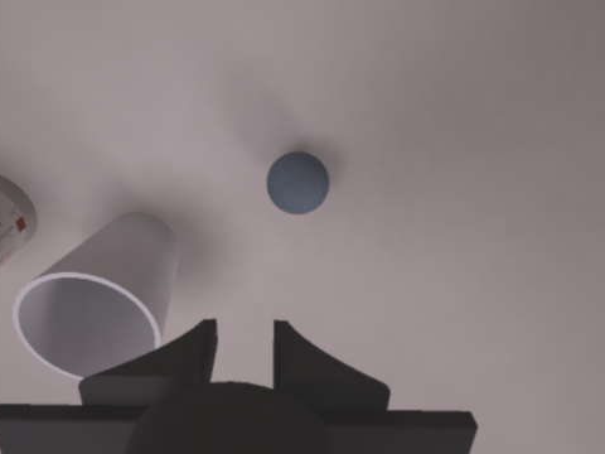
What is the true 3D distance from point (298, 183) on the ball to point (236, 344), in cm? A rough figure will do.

18

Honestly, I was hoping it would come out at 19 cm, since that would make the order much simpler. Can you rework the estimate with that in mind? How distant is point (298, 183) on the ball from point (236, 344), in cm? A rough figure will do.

18

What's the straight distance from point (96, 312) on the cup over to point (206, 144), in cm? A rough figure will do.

14

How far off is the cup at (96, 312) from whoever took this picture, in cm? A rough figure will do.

27

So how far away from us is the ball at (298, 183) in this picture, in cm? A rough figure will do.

24

